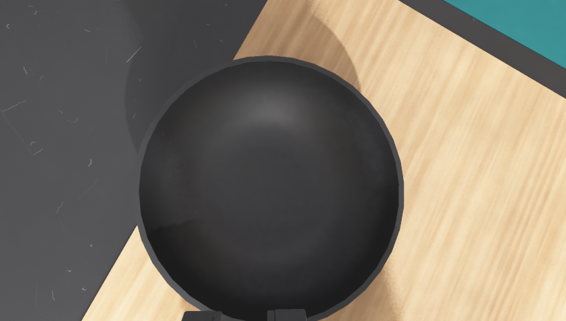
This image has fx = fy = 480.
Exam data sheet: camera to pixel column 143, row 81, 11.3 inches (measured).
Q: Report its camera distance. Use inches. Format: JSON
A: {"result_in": 11.3}
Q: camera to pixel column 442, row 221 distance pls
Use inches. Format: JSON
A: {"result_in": 11.9}
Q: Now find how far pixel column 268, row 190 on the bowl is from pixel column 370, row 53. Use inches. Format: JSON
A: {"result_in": 4.4}
